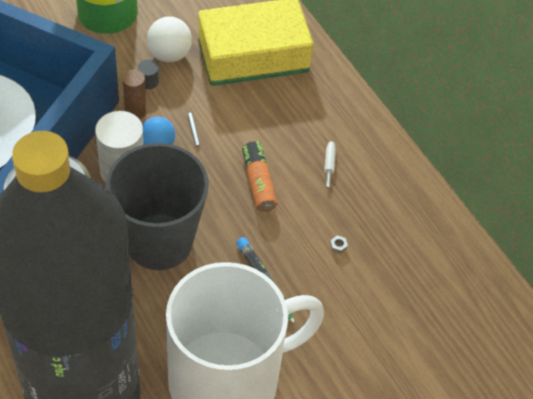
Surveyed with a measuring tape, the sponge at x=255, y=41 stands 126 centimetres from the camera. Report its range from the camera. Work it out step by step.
Distance from the camera: about 126.0 cm (as stated)
So the depth is 126.0 cm.
